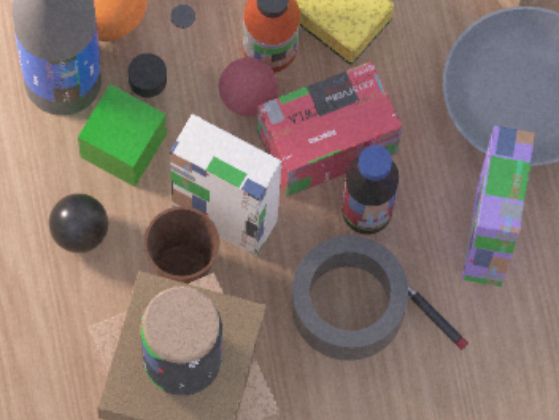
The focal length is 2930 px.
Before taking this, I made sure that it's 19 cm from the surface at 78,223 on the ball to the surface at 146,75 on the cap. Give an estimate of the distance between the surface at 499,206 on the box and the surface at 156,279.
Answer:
35 cm
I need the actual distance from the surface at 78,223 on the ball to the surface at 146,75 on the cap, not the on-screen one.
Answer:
19 cm
